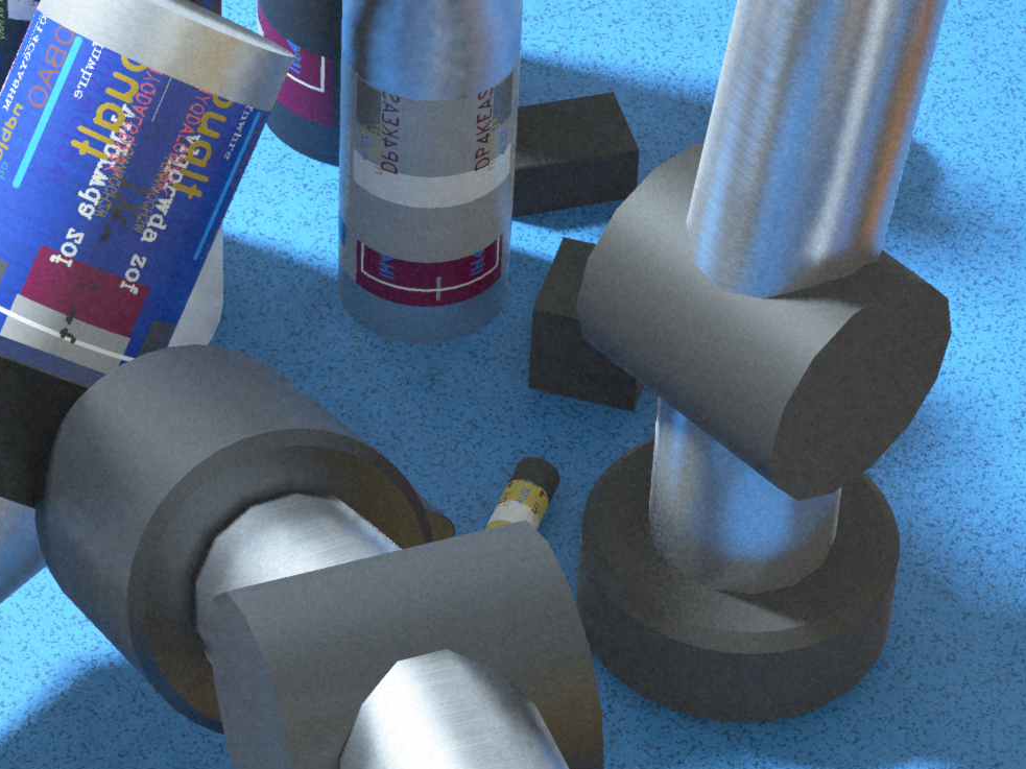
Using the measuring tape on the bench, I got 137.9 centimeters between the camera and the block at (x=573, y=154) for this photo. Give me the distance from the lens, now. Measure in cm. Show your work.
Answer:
Depth ≈ 137.9 cm (your figure)
There's nothing to calculate: the depth is 137.9 cm.
